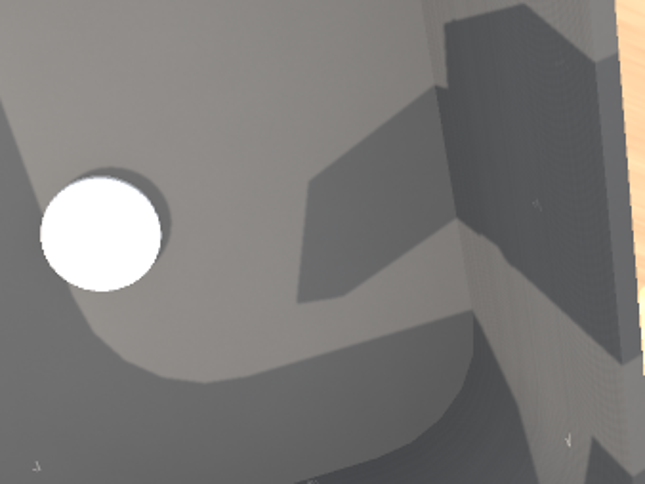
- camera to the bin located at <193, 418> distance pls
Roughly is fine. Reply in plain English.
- In camera coordinates, the bin located at <193, 418> has a depth of 0.17 m.
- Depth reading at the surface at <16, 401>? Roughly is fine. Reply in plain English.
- The surface at <16, 401> is at a depth of 0.16 m.
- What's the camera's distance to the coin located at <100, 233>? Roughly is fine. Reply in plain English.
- Along the camera's viewing axis, the coin located at <100, 233> is 0.15 m out.
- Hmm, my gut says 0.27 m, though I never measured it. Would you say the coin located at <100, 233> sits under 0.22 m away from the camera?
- Yes.
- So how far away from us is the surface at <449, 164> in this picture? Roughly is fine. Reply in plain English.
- The surface at <449, 164> is at a depth of 0.17 m.
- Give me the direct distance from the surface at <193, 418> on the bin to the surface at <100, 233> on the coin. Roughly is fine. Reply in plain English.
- The straight-line distance between the surface at <193, 418> on the bin and the surface at <100, 233> on the coin is 0.04 m.
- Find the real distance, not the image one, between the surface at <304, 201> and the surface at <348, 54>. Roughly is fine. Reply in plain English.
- The segment joining the surface at <304, 201> and the surface at <348, 54> has a length of 0.03 m.
